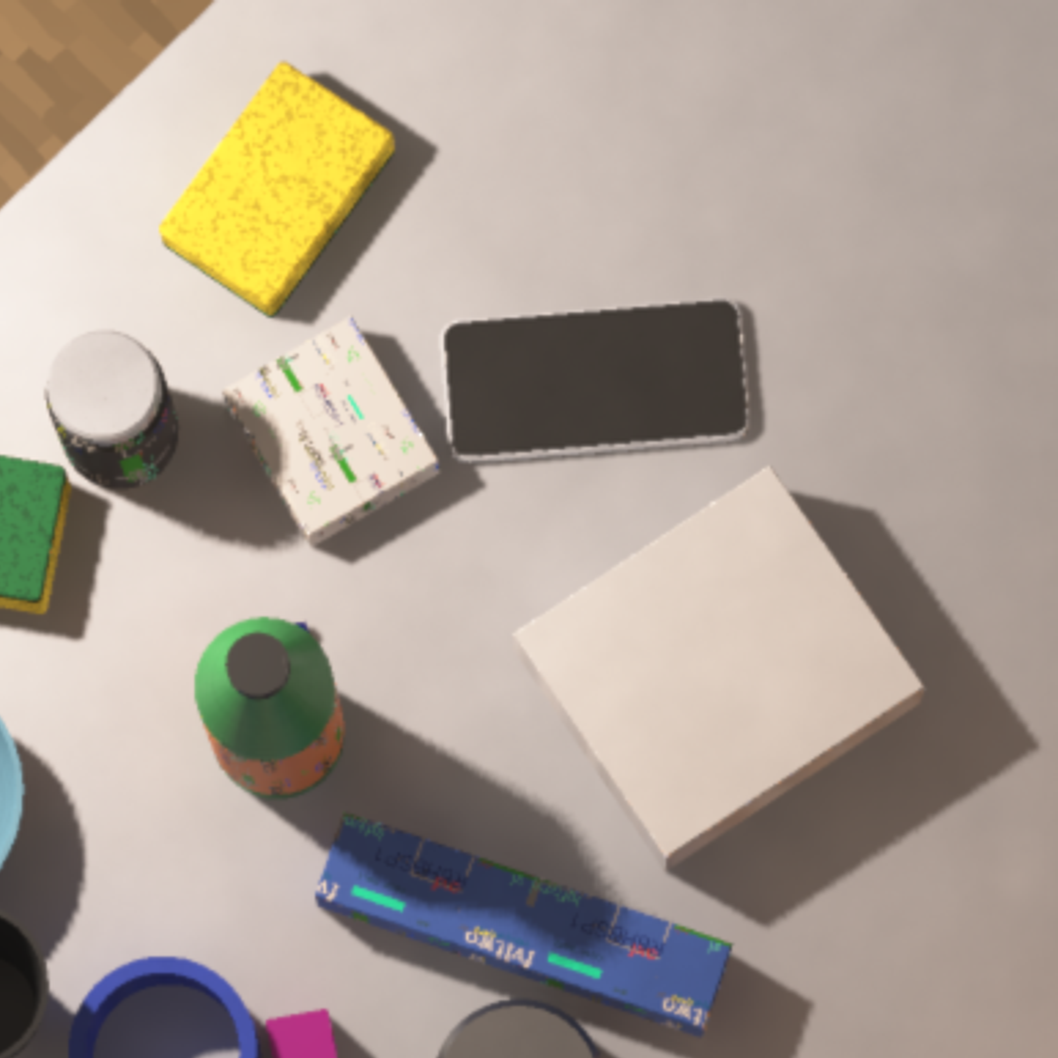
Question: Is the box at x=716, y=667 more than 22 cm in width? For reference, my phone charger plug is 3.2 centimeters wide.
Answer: Nope.

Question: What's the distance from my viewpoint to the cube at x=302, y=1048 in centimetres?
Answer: 275 cm.

